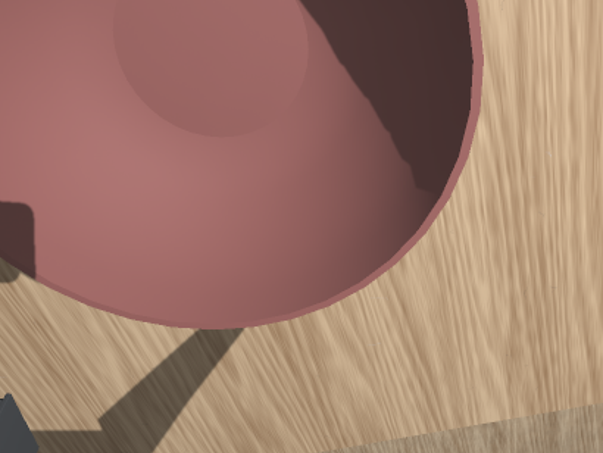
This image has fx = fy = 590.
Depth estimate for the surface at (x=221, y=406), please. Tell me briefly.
About 34.7 centimeters from the camera.
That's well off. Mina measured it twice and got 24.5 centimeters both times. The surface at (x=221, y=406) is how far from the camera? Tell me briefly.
Using the given value, 24.5 centimeters.
